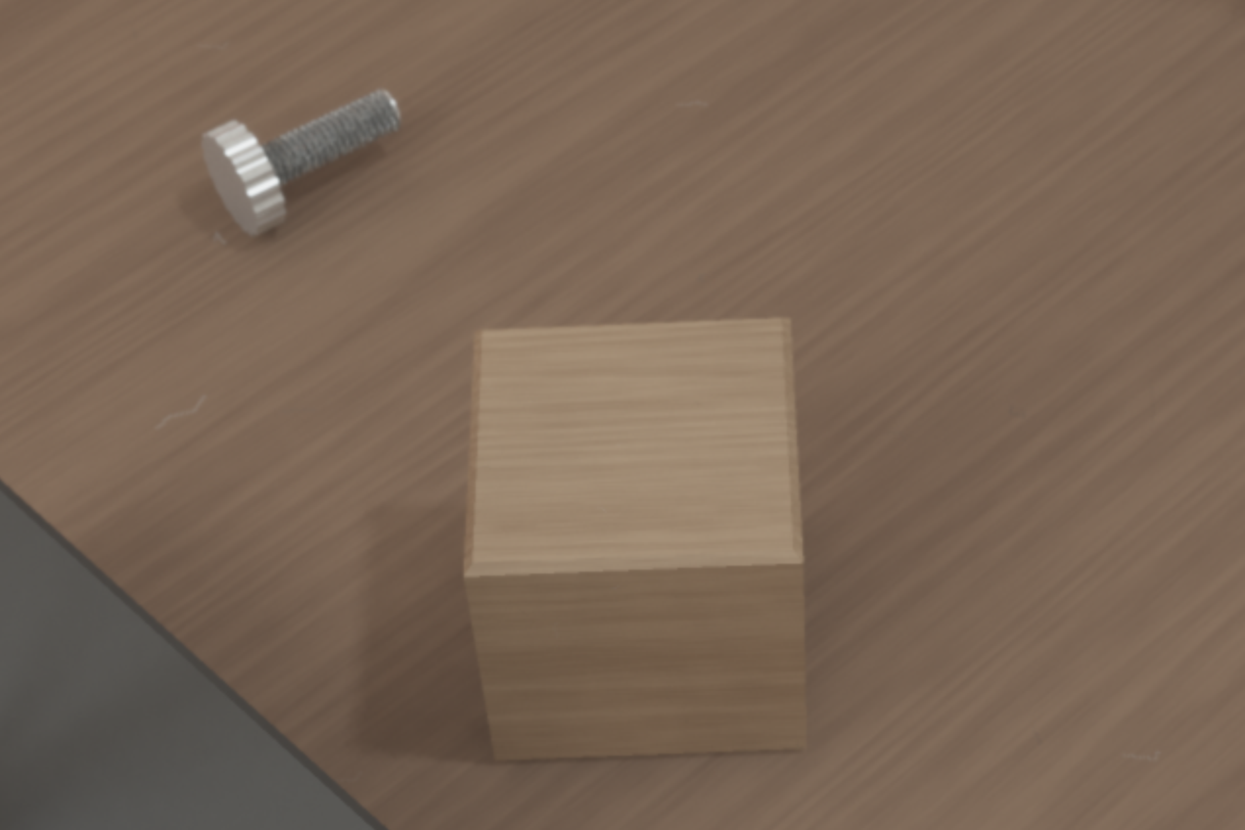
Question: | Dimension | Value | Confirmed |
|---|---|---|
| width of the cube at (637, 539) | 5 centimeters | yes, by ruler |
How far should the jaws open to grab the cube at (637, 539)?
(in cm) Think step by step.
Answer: Physical size = 5.0 cm (as stated)
There's nothing to calculate: the width is 5.0 cm.
